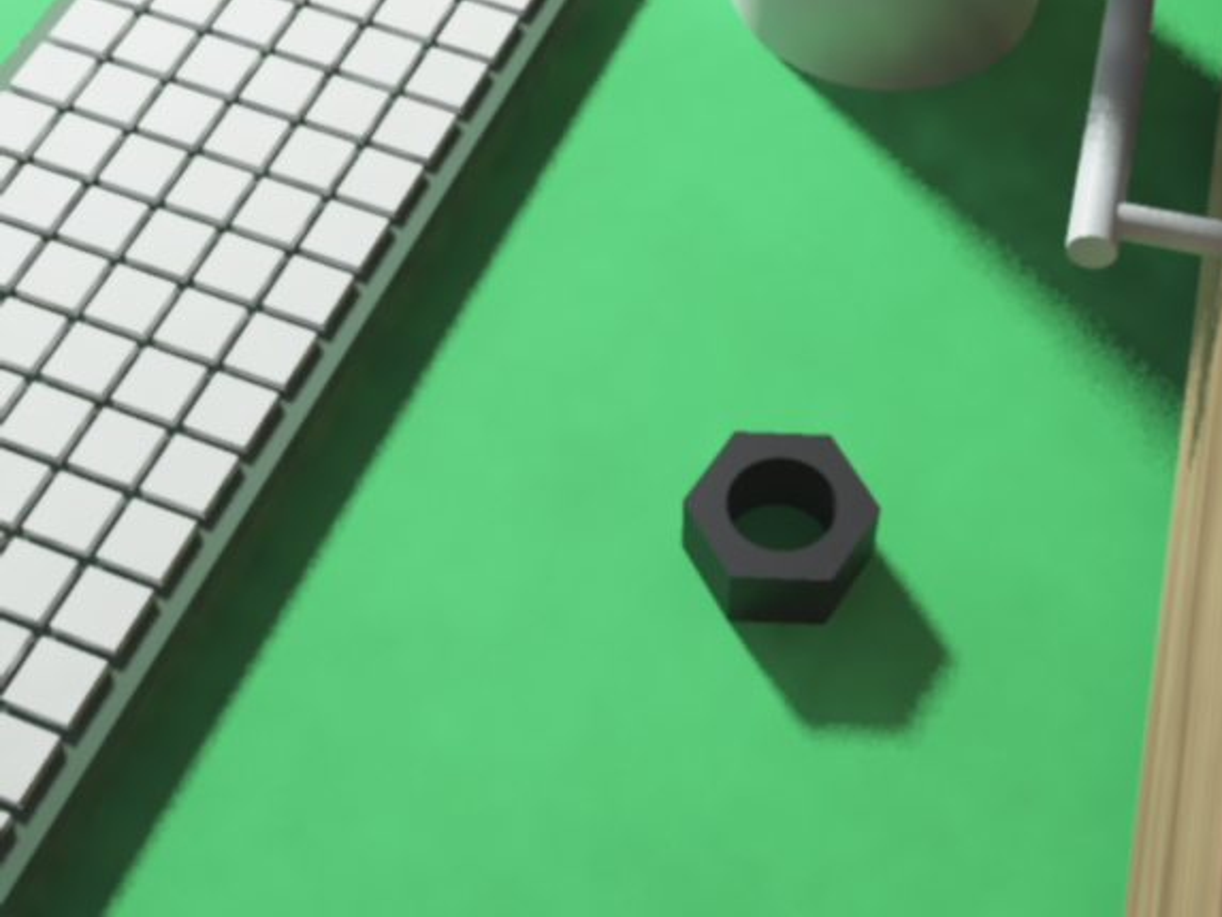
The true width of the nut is 4 cm.
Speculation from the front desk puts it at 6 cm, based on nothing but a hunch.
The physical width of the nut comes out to 4 cm.
